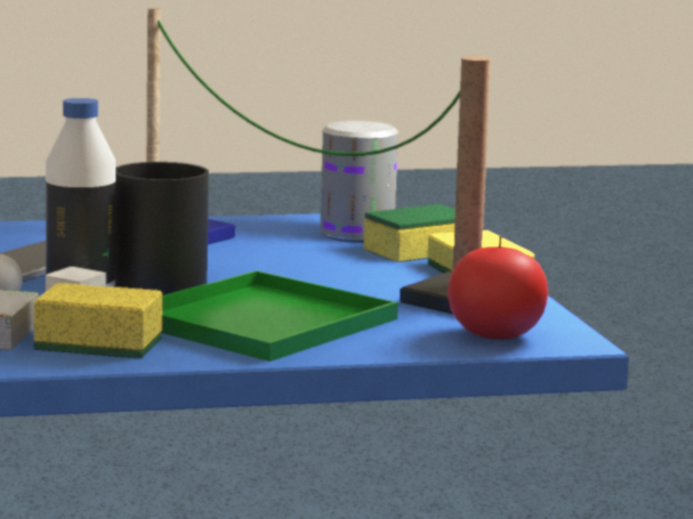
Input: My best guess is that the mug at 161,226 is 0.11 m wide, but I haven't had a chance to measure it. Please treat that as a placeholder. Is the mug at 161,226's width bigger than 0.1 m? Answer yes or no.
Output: no
